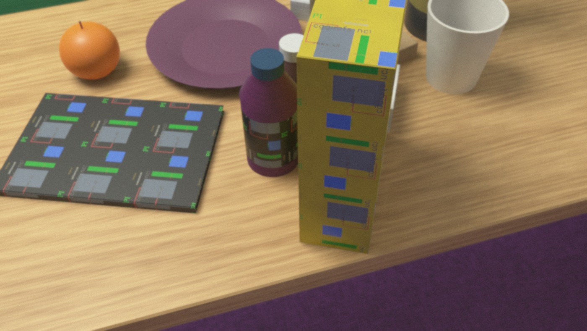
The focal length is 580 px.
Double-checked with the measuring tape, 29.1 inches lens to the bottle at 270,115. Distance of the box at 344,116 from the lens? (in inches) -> 22.5 inches
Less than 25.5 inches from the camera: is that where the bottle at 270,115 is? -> no
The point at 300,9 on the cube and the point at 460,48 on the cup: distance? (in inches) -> 12.9 inches
